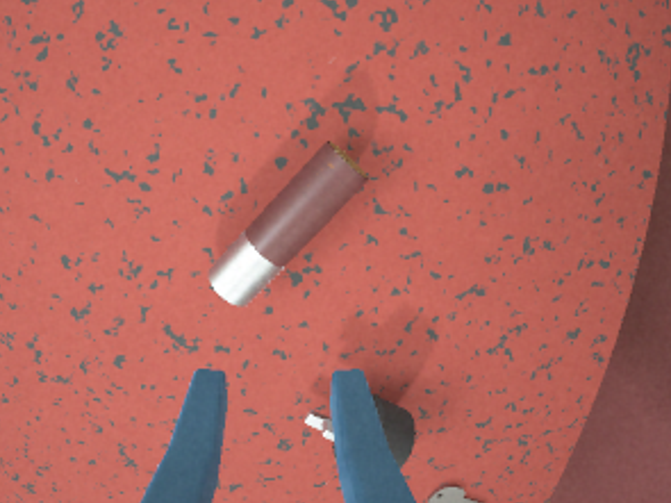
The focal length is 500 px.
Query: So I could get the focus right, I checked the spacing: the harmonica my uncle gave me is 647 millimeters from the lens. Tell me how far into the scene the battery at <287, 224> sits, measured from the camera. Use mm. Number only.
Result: 179
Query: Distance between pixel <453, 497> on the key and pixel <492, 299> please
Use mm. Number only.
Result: 145
